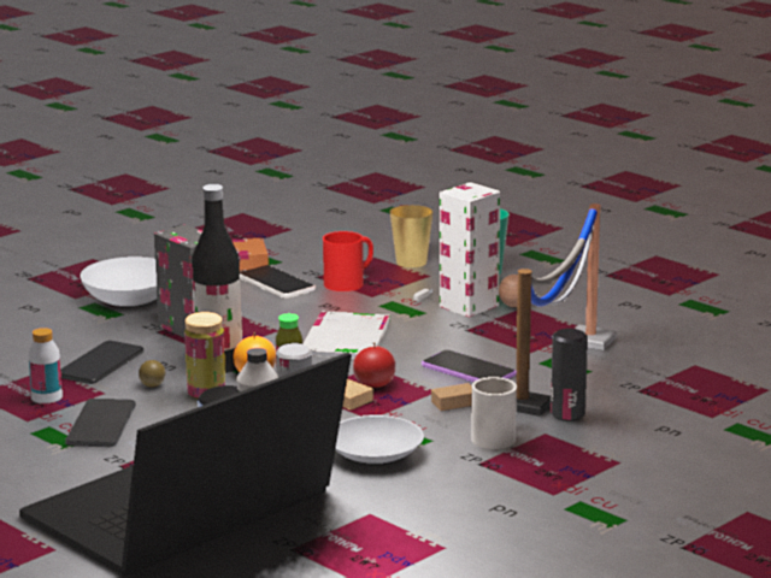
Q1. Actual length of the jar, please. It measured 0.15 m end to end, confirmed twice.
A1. 0.15 m

